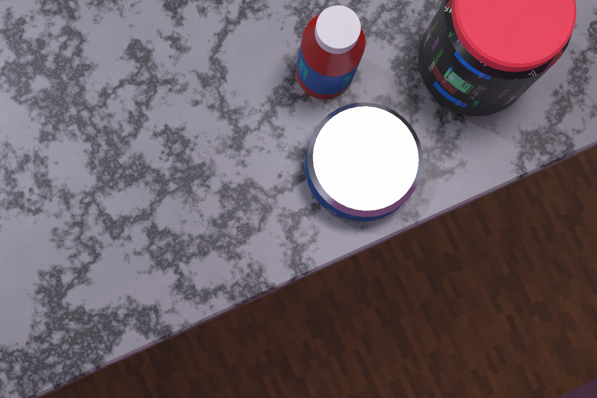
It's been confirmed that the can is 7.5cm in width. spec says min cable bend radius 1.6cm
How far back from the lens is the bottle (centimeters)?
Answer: 67.9cm.
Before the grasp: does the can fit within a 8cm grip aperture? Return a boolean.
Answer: True
